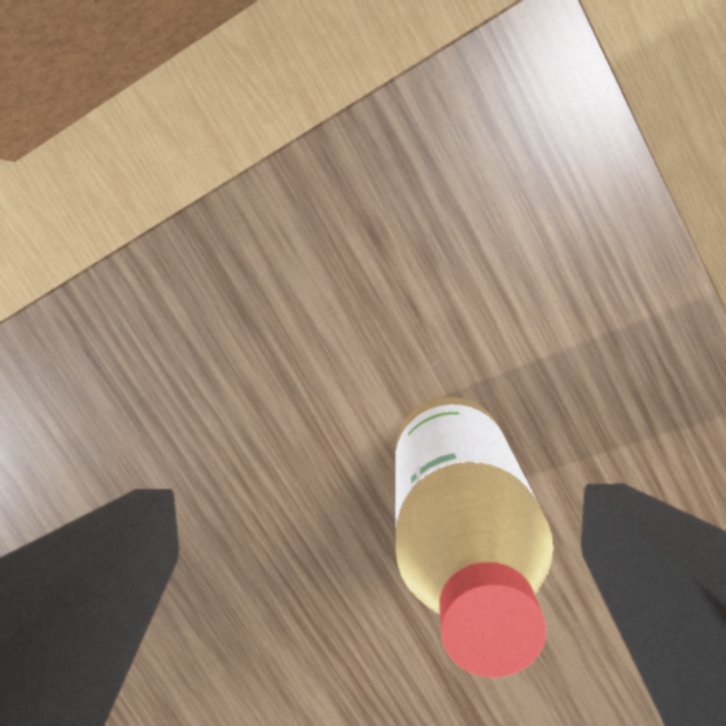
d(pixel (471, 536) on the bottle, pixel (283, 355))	15.9cm
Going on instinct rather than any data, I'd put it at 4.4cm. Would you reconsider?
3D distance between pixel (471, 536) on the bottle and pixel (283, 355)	15.9cm
